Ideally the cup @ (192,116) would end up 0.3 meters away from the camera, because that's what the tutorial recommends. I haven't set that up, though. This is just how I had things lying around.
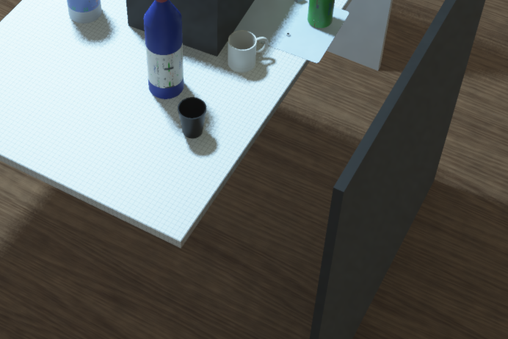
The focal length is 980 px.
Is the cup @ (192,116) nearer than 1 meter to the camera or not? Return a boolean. false
